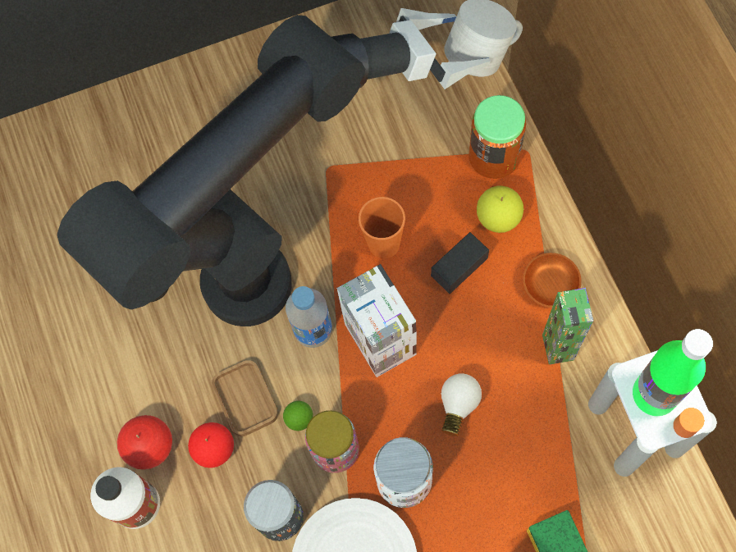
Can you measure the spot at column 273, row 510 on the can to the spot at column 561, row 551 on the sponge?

39 centimeters

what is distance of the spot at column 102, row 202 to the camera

123 centimeters

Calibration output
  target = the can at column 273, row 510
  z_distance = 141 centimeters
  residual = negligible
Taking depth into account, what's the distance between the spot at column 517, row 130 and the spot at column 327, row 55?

30 centimeters

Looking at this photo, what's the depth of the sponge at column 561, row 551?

146 centimeters

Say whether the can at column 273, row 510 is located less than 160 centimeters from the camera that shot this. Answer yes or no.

yes

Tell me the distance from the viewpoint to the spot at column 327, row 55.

147 centimeters

